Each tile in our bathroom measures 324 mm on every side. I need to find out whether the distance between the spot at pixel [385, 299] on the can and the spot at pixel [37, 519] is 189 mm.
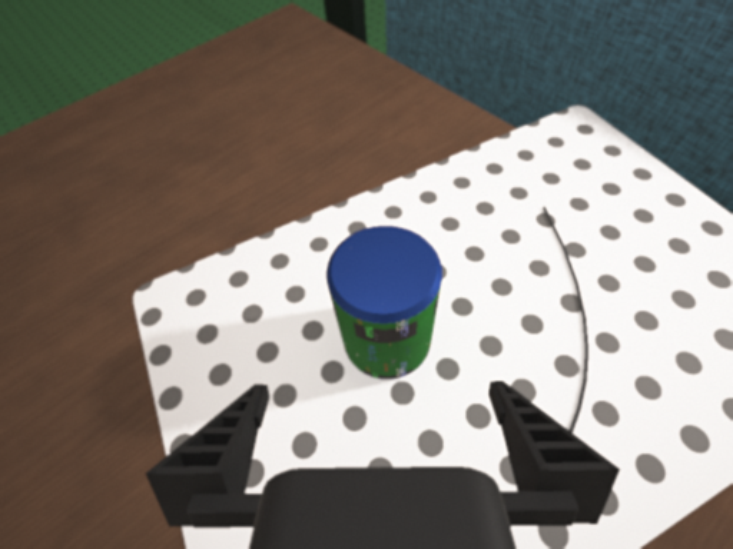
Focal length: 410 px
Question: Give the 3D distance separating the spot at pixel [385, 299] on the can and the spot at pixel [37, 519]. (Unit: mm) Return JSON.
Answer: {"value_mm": 296}

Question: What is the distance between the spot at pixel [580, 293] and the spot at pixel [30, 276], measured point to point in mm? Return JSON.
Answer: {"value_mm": 522}

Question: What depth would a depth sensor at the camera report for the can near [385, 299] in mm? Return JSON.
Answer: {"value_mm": 247}

